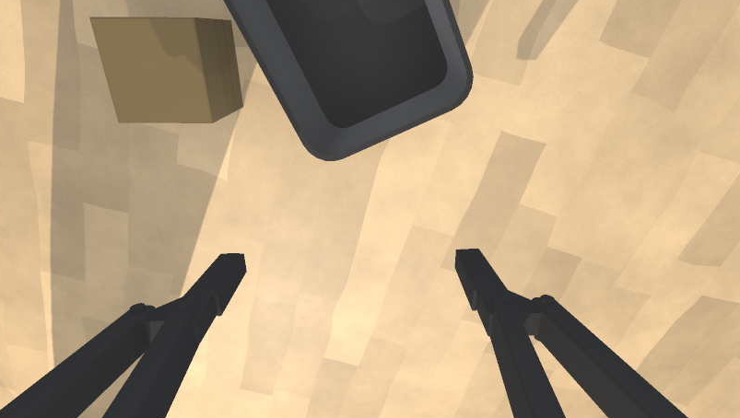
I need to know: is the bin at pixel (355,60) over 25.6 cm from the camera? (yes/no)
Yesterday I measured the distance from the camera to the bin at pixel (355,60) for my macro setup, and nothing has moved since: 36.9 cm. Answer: Yes
